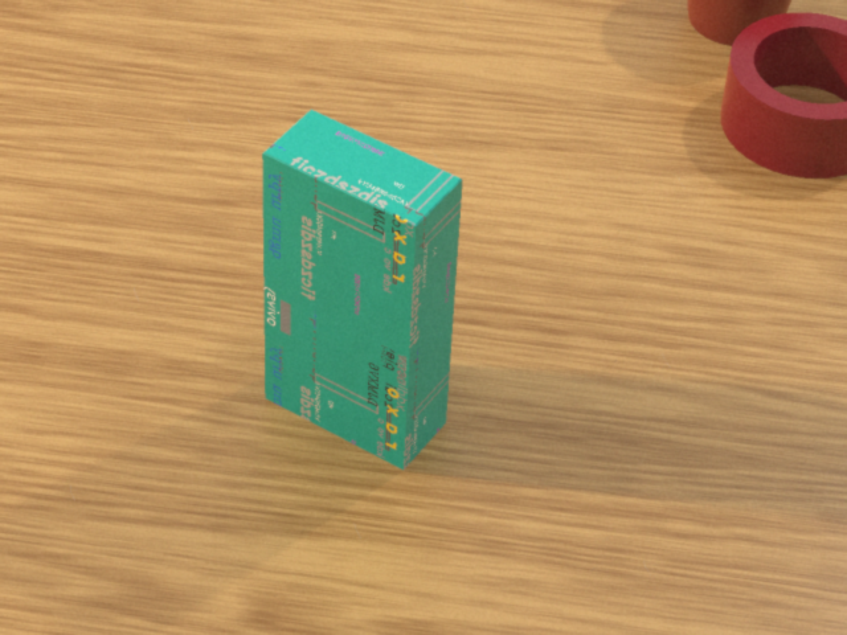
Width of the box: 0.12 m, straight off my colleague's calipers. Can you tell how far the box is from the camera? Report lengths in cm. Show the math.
True size ≈ 12.0 cm (given)
Edges: (264, 283), (454, 296)
Apparent size = √((454 - 264)² + (296 - 283)²) = 190 px
Focal length ≈ 2370 px
Distance from the camera = focal length × true size / apparent size = 2370 × 12.0 / 190 = 149.7 cm
